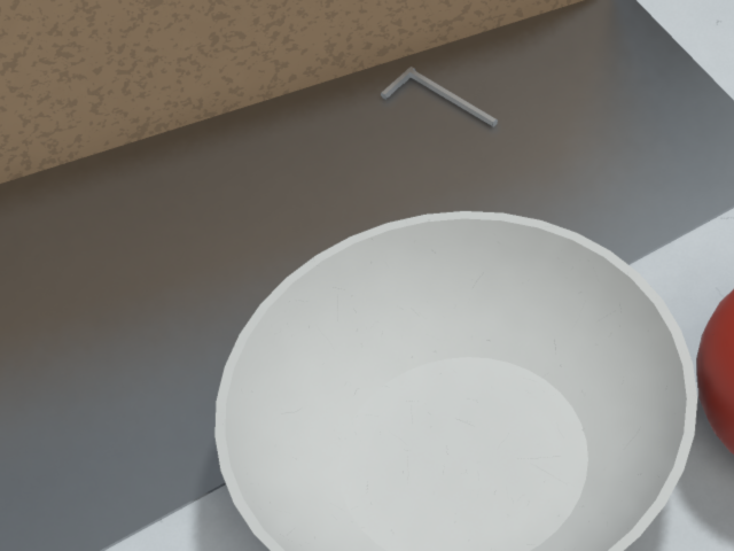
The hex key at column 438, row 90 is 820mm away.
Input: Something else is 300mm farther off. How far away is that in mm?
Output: That would be 1120mm.
